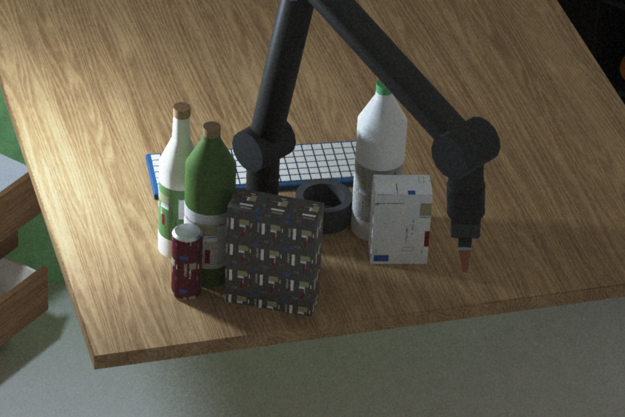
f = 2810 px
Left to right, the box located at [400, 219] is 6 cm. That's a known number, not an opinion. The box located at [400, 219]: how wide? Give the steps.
Physical span ≈ 6.0 cm, as given
There's nothing to calculate: the width is 6.0 cm.
